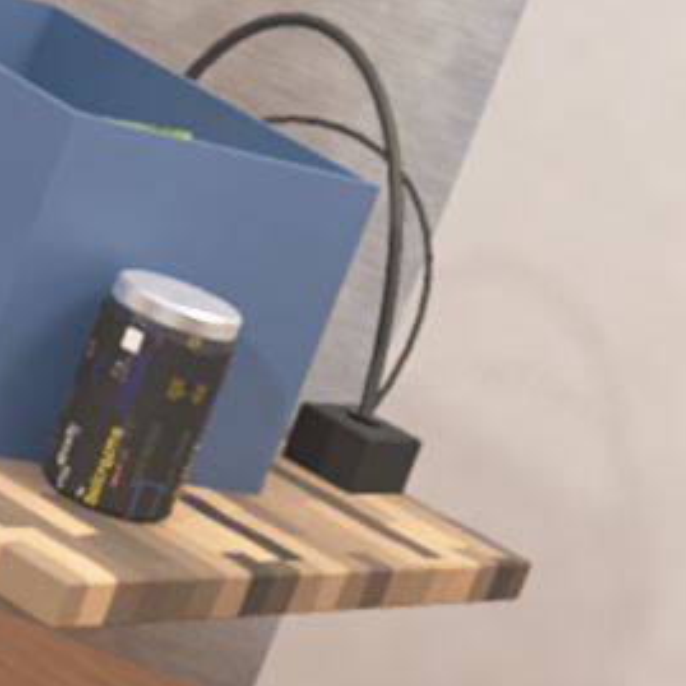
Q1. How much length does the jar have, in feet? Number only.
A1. 0.5

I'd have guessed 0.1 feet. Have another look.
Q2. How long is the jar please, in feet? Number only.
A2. 0.5

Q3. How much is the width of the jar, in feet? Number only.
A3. 0.3

